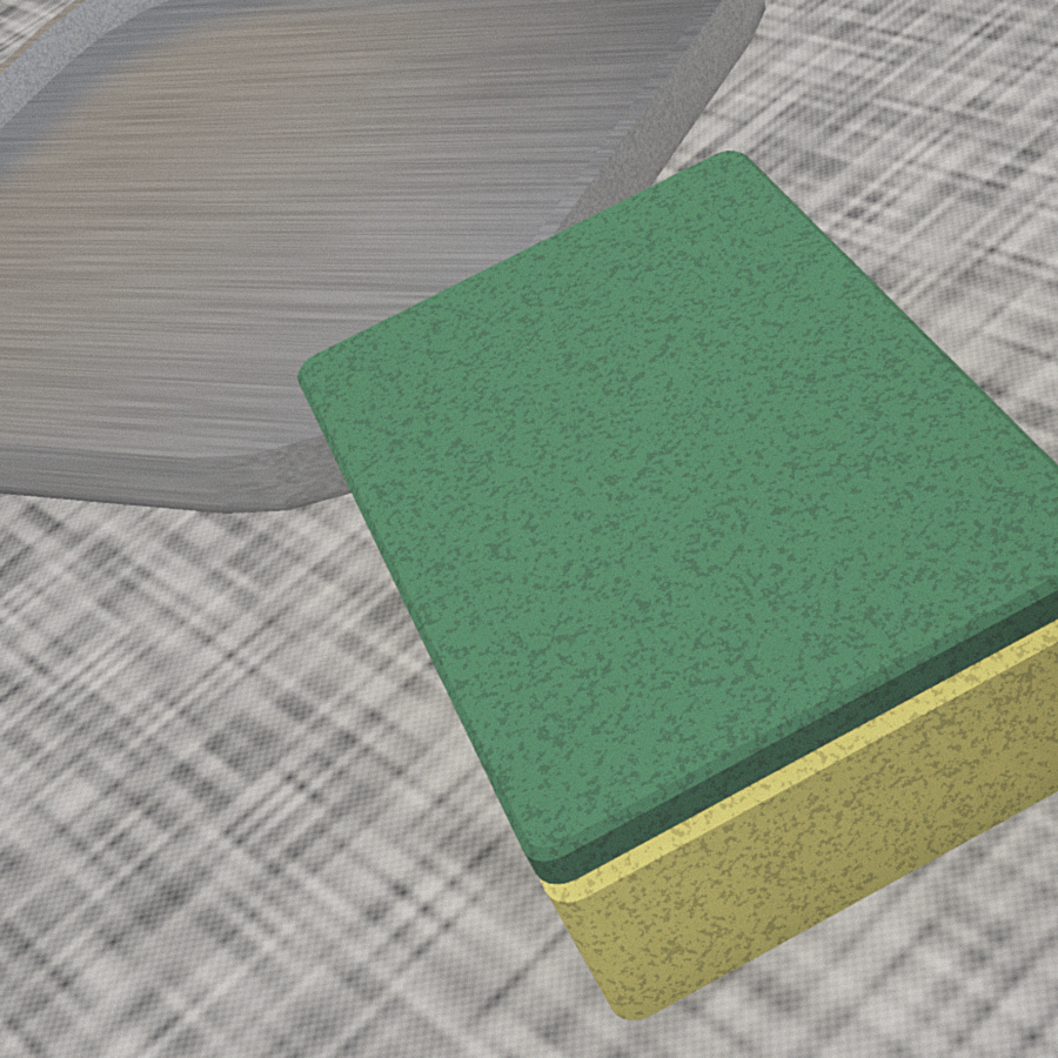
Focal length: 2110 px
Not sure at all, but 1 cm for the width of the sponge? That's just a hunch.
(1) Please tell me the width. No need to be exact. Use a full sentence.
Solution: Edge to edge, the sponge spans 7 cm.
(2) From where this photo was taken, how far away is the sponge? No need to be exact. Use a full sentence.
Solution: In camera coordinates, the sponge has a depth of 24 cm.
